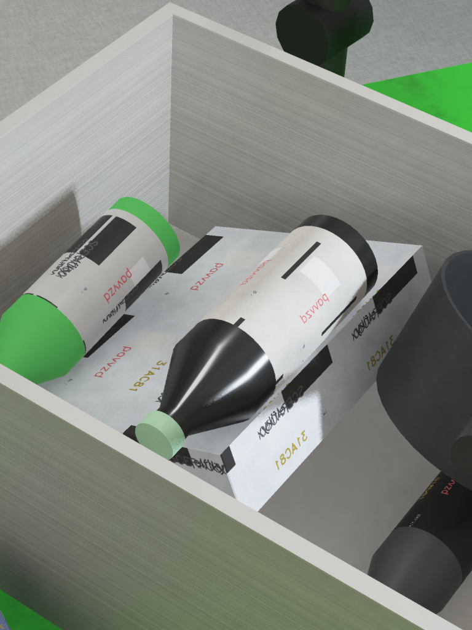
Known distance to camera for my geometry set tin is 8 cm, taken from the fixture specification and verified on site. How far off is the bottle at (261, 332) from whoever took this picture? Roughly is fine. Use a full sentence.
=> The range from the camera to the bottle at (261, 332) is 101 cm.
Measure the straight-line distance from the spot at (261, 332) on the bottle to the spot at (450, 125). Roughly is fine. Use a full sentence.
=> A straight line from the spot at (261, 332) on the bottle to the spot at (450, 125) would be 24 cm long.
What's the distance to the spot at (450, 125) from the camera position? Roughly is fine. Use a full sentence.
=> The range from the camera to the spot at (450, 125) is 114 cm.
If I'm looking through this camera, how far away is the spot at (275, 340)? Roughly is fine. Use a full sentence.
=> The distance from the camera to the spot at (275, 340) is 101 cm.
